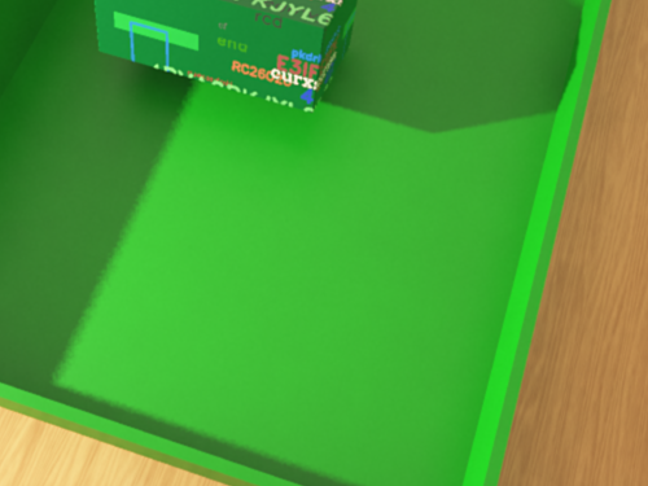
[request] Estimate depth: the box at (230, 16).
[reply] The distance from the camera to the box at (230, 16) is 48.9 centimetres.
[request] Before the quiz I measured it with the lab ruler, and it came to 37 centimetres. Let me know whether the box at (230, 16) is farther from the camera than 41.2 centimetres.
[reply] No
